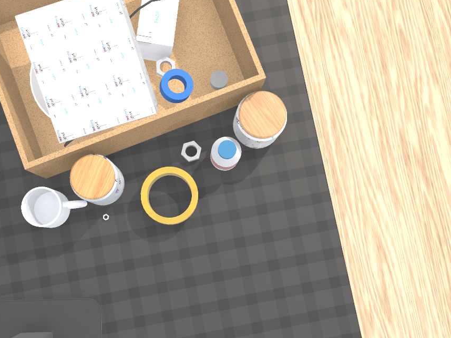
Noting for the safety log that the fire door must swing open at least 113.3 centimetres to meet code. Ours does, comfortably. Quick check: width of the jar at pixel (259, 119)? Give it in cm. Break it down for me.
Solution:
Distance from the camera ≈ 121.3 cm
Opposite edges: (236, 111), (284, 127)
Span in the image = √((284 - 236)² + (127 - 111)²) = 51 px
Focal length ≈ 750 px
Actual span = distance from the camera × span in the image / focal length = 121.3 × 51 / 750 = 8.2 cm
